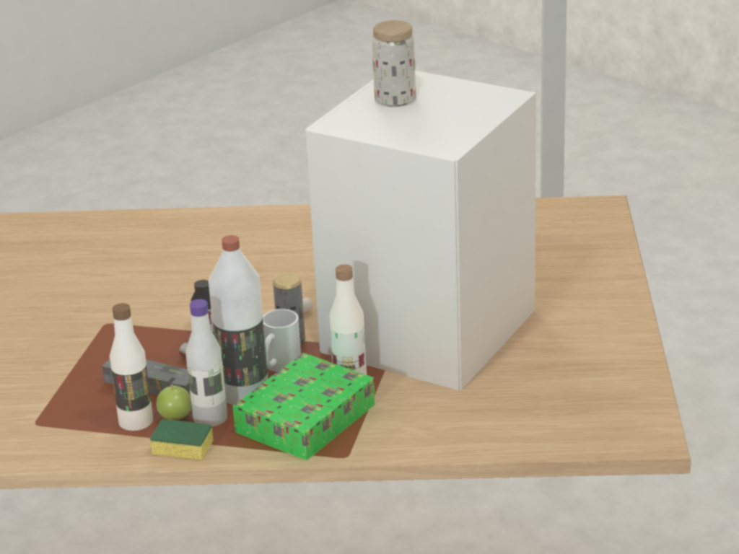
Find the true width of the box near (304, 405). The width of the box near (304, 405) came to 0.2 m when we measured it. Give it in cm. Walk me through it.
True span ≈ 20.0 cm, as given
There's nothing to calculate: the width is 20.0 cm.
